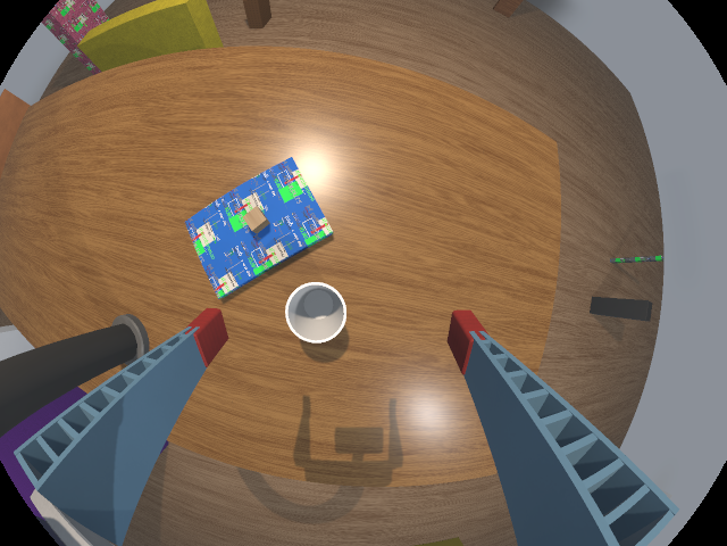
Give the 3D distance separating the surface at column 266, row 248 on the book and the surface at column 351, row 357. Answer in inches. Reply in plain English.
My estimate is 7.7 inches.
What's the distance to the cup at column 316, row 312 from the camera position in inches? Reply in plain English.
Its depth is about 13.7 inches.
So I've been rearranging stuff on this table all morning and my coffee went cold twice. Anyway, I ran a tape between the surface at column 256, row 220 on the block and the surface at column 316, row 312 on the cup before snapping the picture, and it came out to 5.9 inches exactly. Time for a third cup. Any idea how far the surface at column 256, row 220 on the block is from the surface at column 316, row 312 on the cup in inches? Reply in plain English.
5.9 inches, as you mentioned.
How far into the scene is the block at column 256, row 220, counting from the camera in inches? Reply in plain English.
It's 11.9 inches away.
